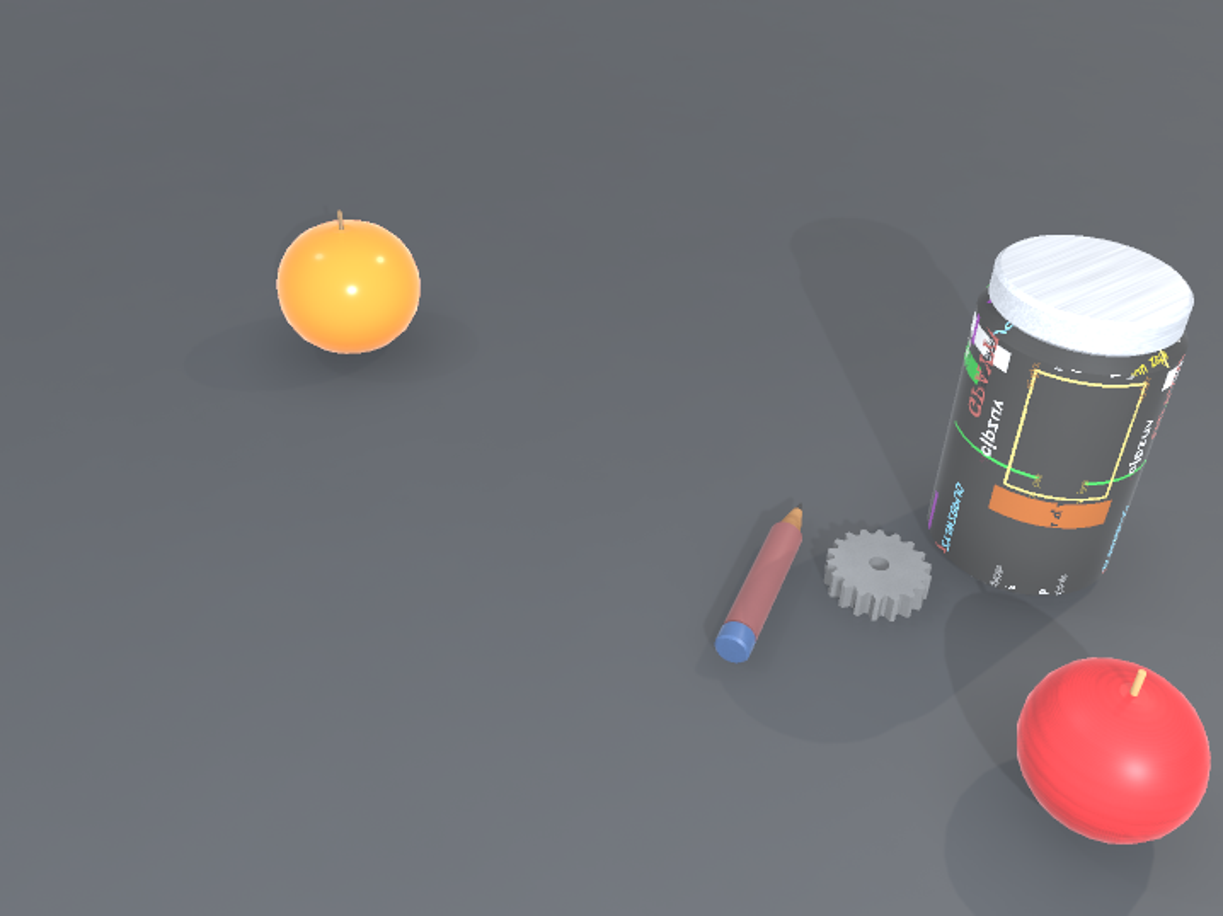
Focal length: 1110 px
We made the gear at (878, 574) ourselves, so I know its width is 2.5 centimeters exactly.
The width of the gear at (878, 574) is 2.5 centimeters.
